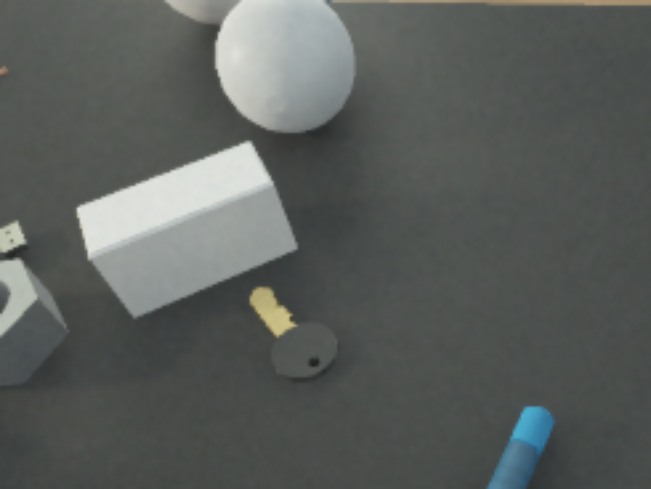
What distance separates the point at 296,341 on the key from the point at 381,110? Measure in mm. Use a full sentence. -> A string stretched from the point at 296,341 on the key to the point at 381,110 would measure 126 millimeters.
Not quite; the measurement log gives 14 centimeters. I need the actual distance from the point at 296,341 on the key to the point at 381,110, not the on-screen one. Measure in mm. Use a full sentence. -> A straight line from the point at 296,341 on the key to the point at 381,110 would be 140 millimeters long.
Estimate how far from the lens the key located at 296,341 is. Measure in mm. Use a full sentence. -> Relative to the camera, the key located at 296,341 sits at a depth of 260 millimeters.
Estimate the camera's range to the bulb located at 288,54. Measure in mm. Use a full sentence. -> The bulb located at 288,54 sits 305 millimeters from the camera.
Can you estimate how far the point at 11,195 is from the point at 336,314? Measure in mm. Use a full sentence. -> The vector from the point at 336,314 to the point at 11,195 has a length of 182 millimeters.
